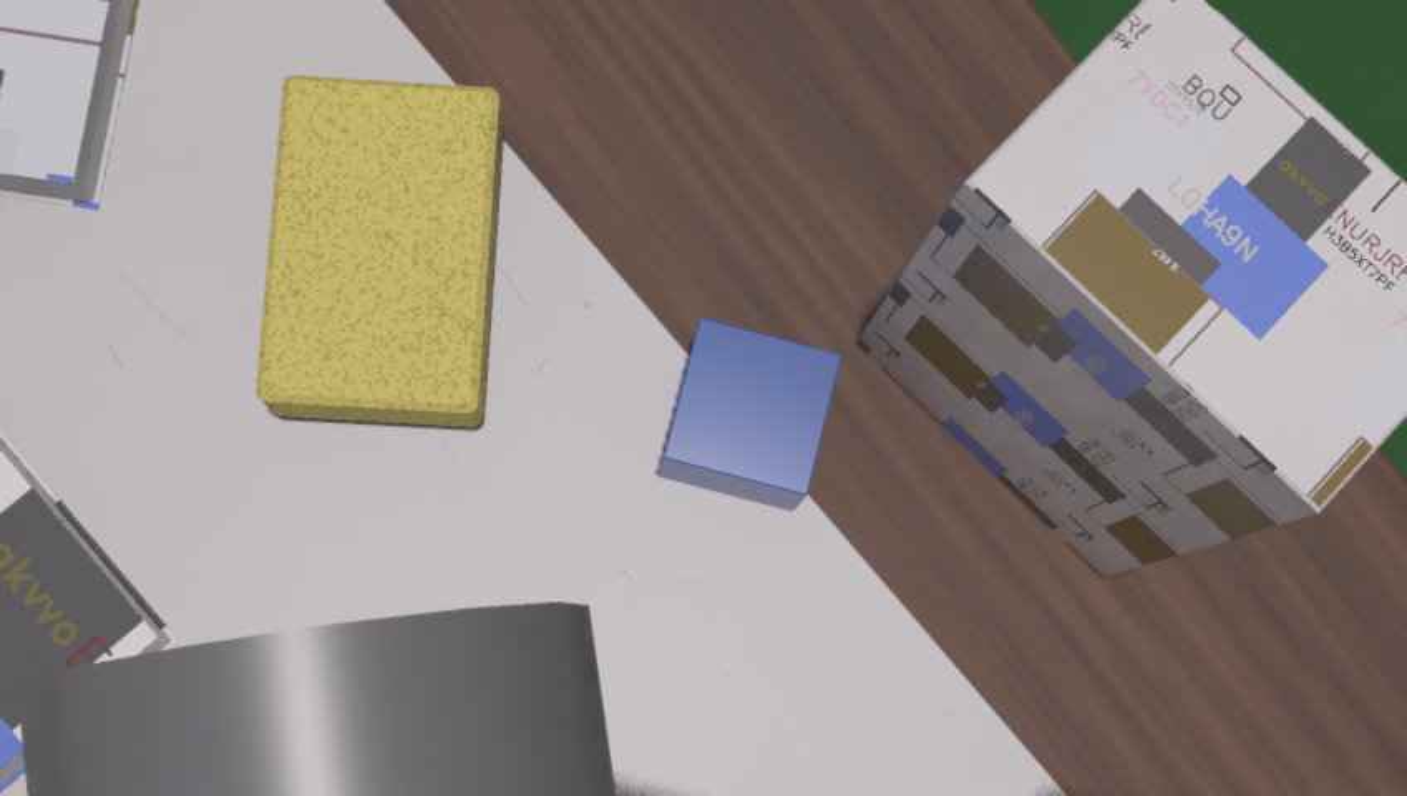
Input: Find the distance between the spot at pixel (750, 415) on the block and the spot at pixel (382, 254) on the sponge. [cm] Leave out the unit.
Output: 10.6
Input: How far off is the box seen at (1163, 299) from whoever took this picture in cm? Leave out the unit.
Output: 39.2
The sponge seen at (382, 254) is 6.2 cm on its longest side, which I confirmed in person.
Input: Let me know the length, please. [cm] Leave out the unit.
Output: 6.2
